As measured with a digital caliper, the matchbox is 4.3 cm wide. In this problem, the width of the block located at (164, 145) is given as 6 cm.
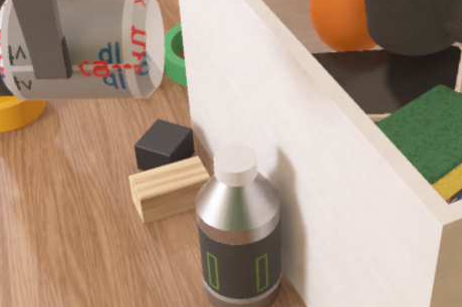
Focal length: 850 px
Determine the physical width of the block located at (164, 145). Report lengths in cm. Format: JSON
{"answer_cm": 6}

